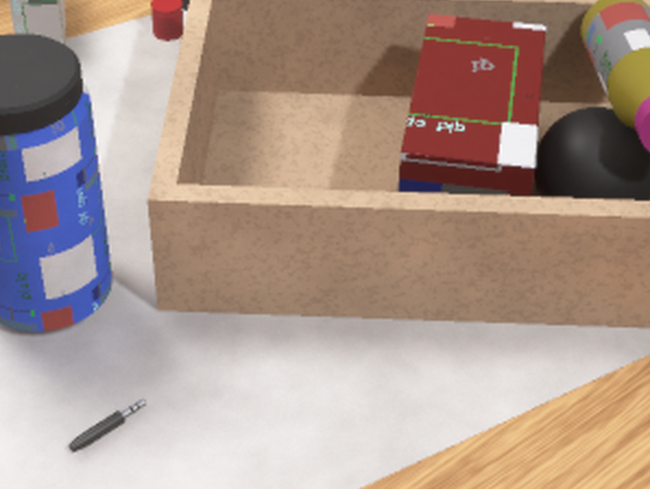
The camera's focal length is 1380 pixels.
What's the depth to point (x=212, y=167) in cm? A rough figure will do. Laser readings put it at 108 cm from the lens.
108 cm
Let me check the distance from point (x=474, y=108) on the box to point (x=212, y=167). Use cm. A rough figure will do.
roughly 23 cm
